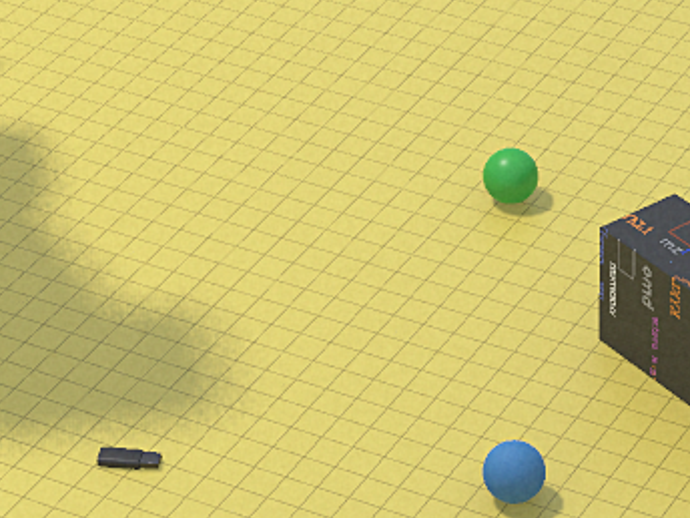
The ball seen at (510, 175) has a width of 0.04m.
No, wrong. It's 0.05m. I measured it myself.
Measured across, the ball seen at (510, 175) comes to 0.05m.
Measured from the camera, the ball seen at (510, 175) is 3.04m away.
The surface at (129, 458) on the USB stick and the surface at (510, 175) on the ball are 0.51m apart.
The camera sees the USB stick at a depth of 2.76m.
